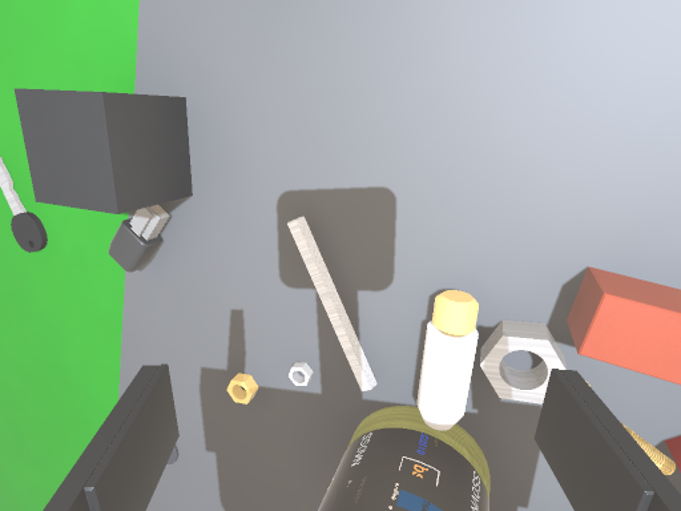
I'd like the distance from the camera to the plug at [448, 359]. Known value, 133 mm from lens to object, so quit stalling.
133 mm

